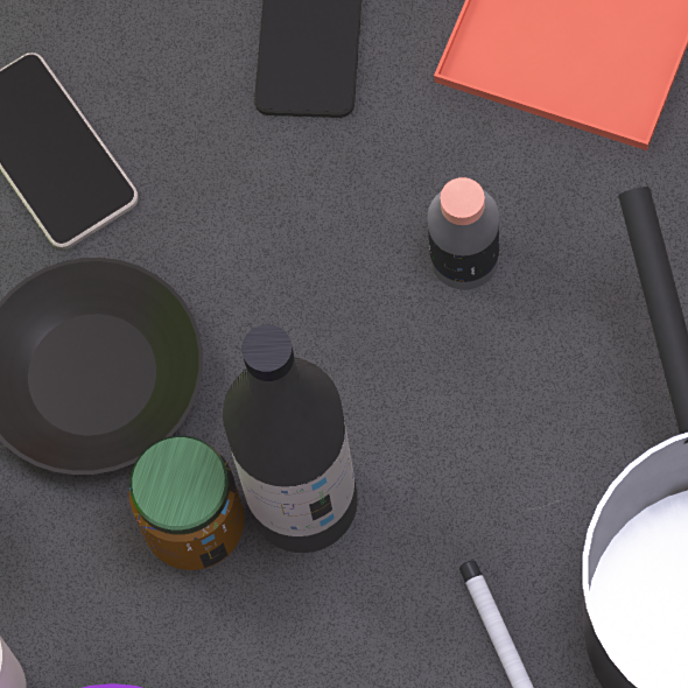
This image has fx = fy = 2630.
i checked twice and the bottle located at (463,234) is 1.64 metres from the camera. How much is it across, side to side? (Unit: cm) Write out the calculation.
Distance ≈ 164.0 cm, as given
Endpoints: (428, 233), (498, 233)
Span in the image = 498 − 428 = 70 px
Real span = distance × span in the image ÷ focal length = 164.0 × 70 ÷ 2630 = 4.4 cm
